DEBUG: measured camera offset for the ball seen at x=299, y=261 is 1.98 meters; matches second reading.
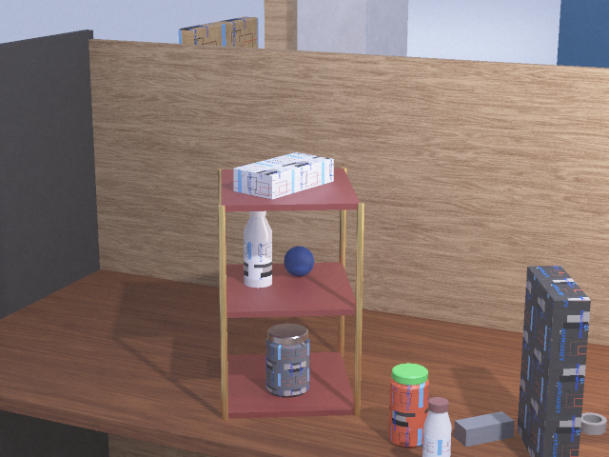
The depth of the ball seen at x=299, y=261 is 1.98 meters.
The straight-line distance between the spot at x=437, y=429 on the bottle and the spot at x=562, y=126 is 0.76 meters.
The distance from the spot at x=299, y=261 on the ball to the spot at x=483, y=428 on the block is 0.44 meters.
